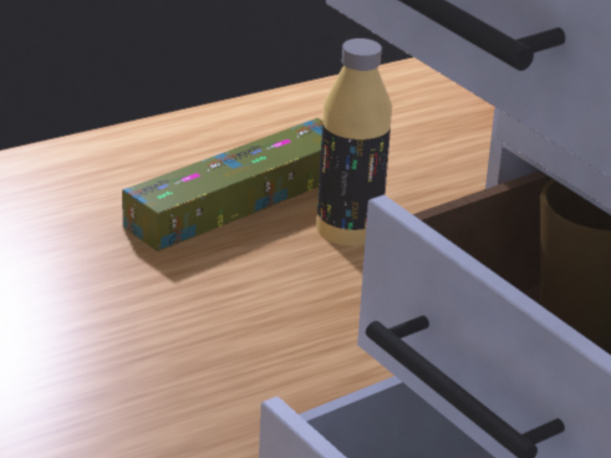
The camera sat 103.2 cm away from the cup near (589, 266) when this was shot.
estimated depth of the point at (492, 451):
99.2 cm.
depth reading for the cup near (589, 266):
103.2 cm.
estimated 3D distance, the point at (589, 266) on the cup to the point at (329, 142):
39.4 cm.
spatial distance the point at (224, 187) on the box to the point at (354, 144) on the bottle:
11.8 cm.
